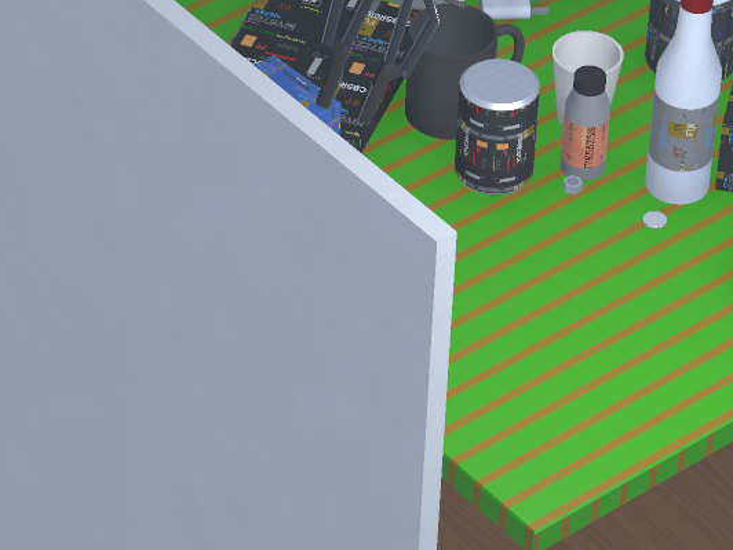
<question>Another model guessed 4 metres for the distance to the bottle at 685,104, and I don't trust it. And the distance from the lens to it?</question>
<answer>3.85 metres</answer>
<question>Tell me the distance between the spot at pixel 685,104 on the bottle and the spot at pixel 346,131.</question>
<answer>0.33 metres</answer>
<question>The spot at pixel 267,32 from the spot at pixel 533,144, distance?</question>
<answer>0.31 metres</answer>
